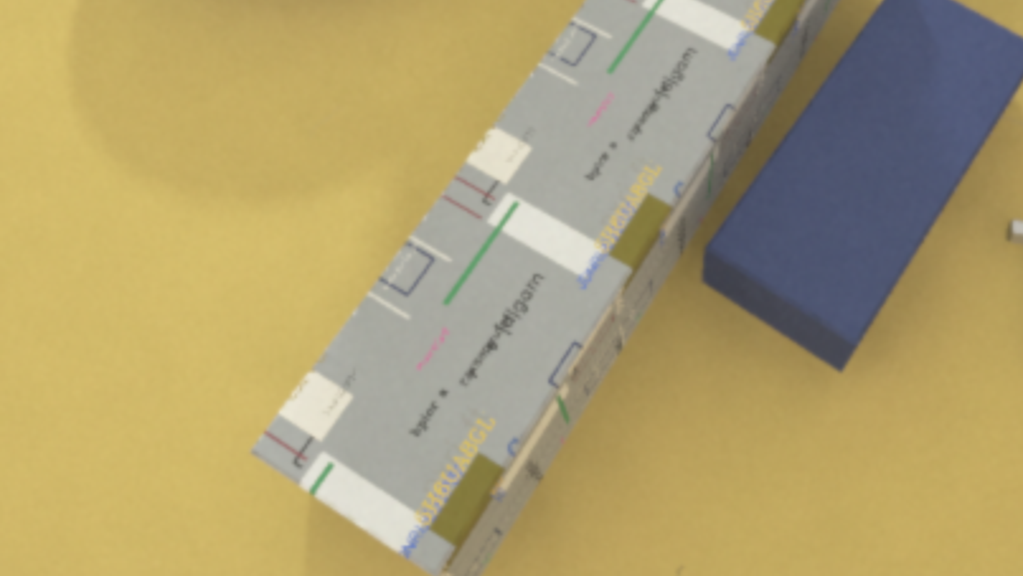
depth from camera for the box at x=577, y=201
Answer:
22.6 centimeters
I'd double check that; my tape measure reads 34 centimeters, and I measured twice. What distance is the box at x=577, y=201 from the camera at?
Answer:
34 centimeters
